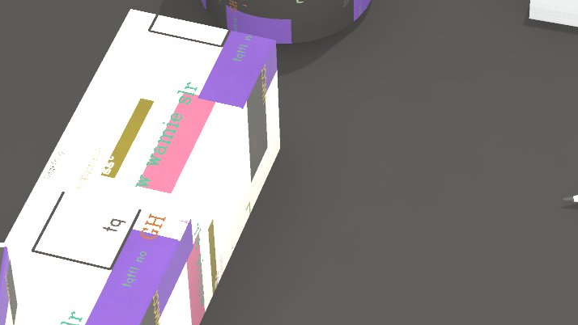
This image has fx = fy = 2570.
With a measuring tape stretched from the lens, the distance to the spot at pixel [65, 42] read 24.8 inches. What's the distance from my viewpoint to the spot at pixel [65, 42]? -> 24.8 inches
